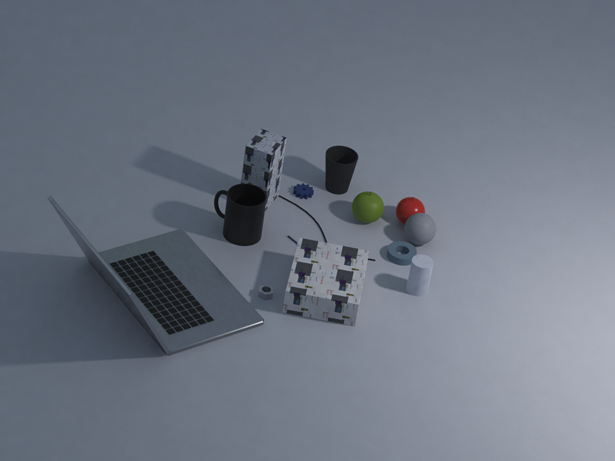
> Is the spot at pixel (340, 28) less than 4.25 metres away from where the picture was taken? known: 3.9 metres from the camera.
yes
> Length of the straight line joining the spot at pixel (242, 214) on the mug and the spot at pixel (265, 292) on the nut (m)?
~0.16 metres
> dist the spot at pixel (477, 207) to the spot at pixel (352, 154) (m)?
~0.26 metres
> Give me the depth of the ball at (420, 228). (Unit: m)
~3.28 metres
